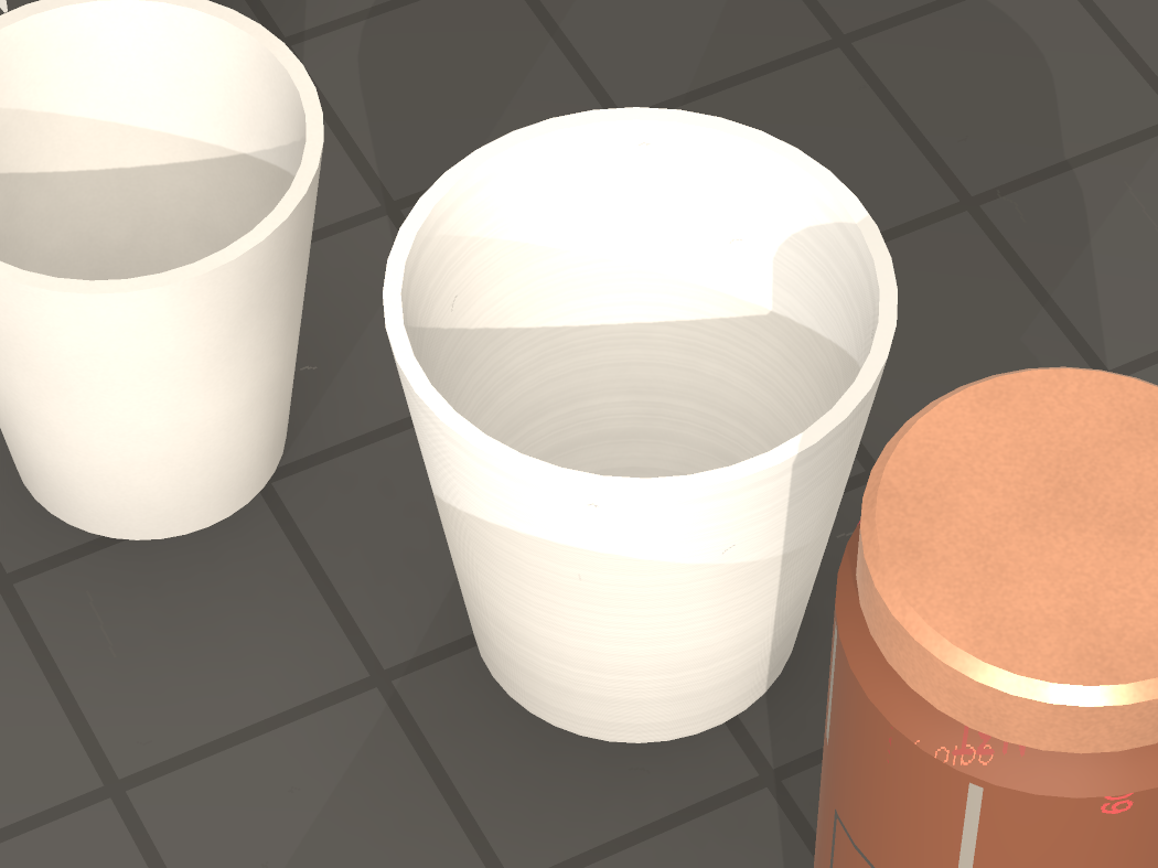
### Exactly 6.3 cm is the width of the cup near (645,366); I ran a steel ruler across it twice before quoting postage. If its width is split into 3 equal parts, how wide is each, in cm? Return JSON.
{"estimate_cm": 2.1}

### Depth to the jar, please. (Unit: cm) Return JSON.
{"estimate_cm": 43.7}

